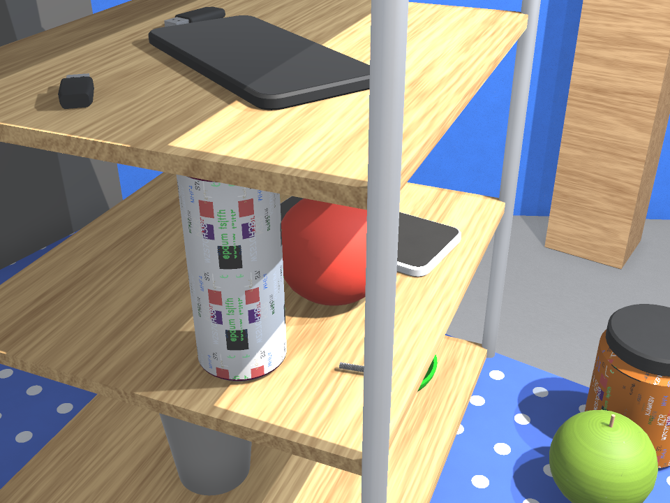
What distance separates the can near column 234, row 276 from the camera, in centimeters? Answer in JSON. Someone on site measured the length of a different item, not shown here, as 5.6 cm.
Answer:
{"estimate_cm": 40.3}
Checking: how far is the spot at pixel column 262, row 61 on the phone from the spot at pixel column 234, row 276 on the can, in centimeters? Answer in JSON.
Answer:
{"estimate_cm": 12.5}
